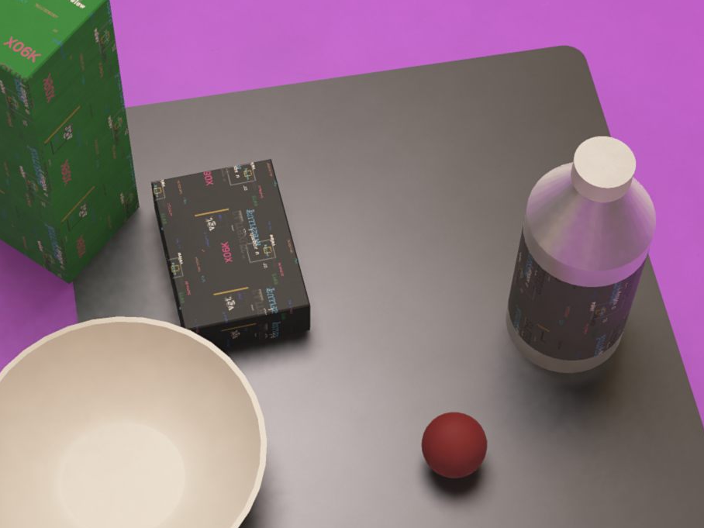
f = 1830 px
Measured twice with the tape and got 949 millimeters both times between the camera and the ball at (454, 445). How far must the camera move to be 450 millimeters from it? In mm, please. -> 499 millimeters.
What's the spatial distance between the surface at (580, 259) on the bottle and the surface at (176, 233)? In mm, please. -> 235 millimeters.
